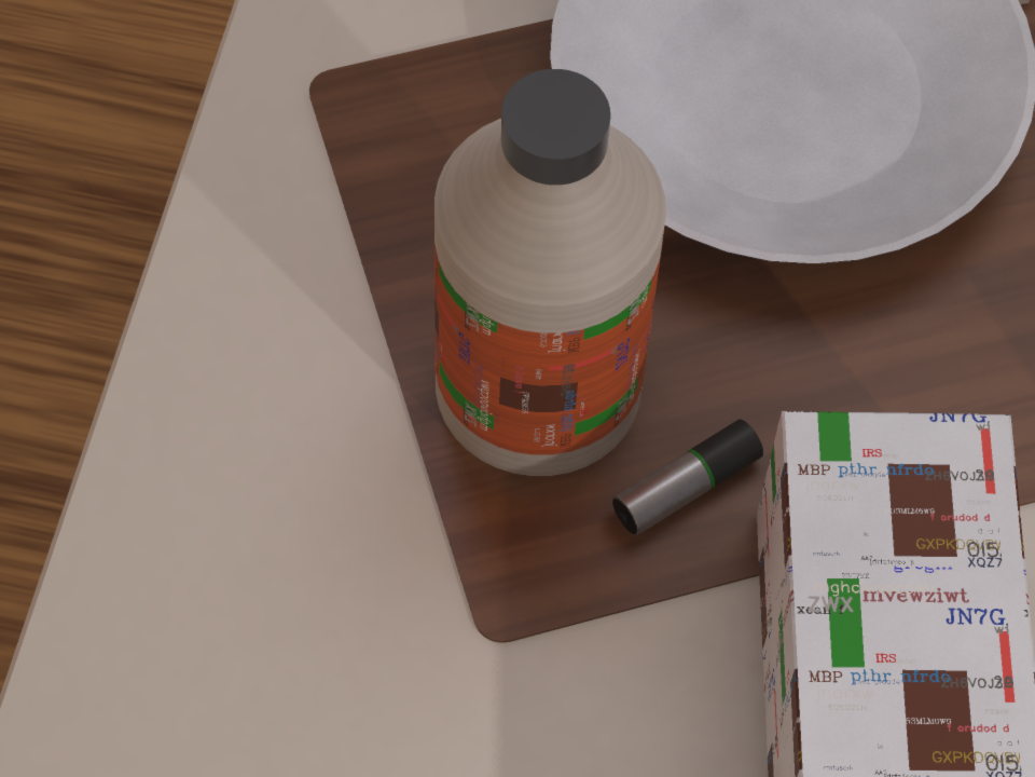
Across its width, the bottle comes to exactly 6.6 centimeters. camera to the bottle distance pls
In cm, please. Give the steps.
Actual span ≈ 6.6 cm (from the question)
Edge pixels: (435, 272), (658, 272)
Apparent span = 658 - 435 = 223 px
Focal length ≈ 2600 px
Distance = focal length · actual span / apparent span = 2600 · 6.6 / 223 = 77.0 cm
